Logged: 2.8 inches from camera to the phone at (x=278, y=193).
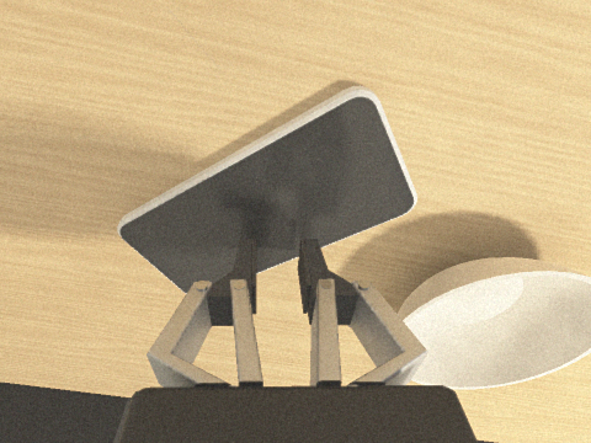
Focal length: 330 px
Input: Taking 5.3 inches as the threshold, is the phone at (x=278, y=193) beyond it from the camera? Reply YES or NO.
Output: NO.
